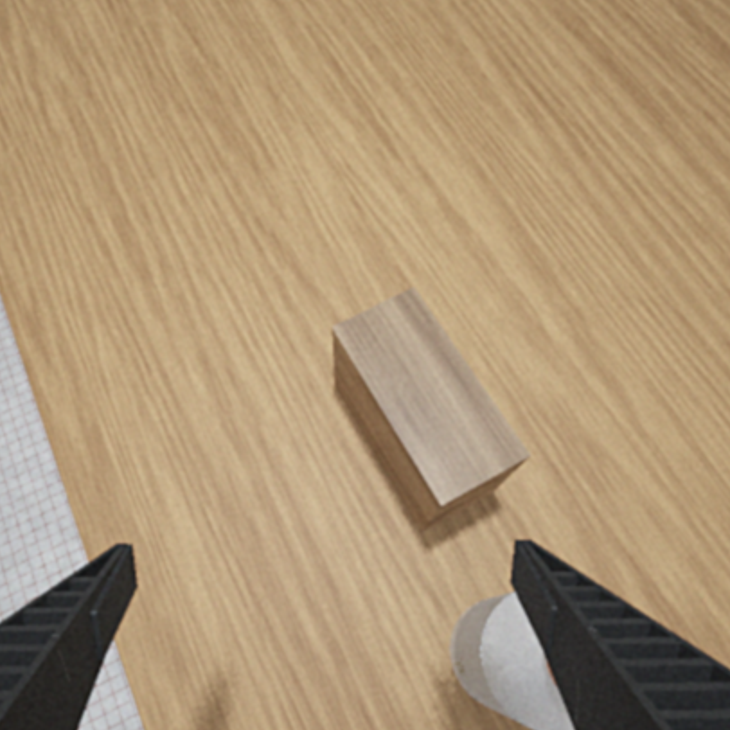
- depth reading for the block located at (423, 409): 12.1 inches
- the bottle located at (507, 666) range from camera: 9.2 inches
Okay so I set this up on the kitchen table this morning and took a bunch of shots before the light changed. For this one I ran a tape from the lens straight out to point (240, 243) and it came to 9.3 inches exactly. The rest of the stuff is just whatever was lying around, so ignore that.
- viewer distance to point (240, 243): 9.3 inches
